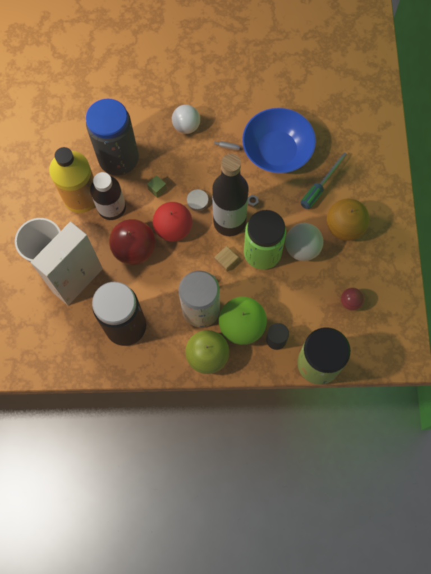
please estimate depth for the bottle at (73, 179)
1232 mm
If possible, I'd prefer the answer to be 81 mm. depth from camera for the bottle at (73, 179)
1232 mm
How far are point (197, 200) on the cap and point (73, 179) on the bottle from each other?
233 mm
